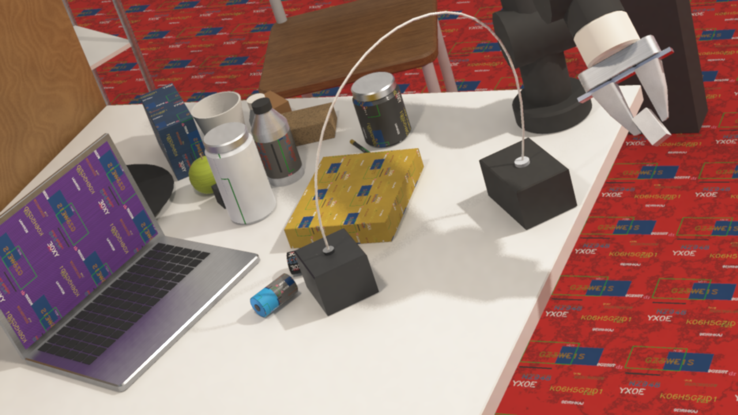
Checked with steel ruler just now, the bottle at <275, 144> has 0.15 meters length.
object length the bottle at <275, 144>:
0.15 meters
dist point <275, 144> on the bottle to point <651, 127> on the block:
0.71 meters
